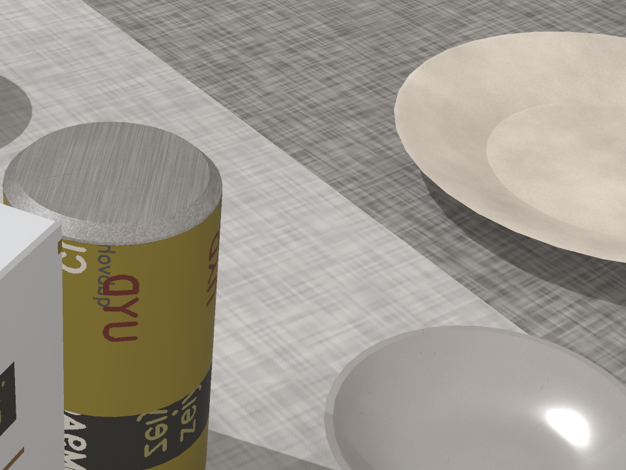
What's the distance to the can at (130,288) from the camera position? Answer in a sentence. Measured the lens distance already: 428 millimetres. The stated value is 428 millimetres.
